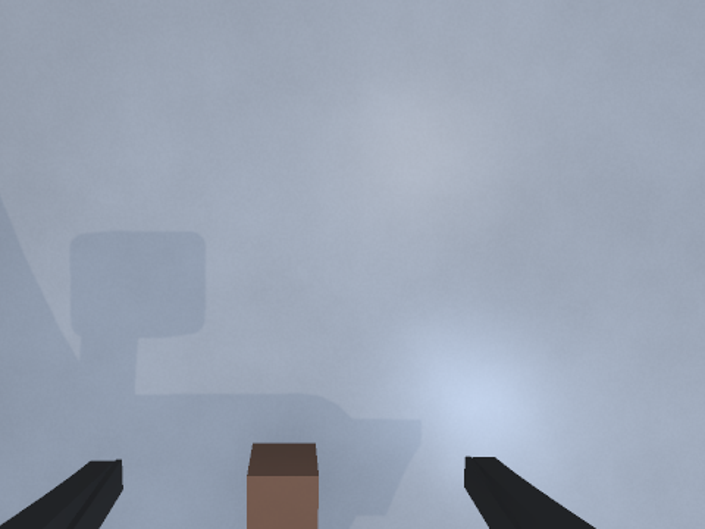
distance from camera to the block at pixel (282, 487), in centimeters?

12.4 cm.

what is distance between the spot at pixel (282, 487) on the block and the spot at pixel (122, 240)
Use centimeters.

7.8 cm.

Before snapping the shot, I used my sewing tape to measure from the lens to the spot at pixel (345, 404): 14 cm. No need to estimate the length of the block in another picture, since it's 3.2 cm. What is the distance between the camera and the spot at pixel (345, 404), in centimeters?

14 cm.

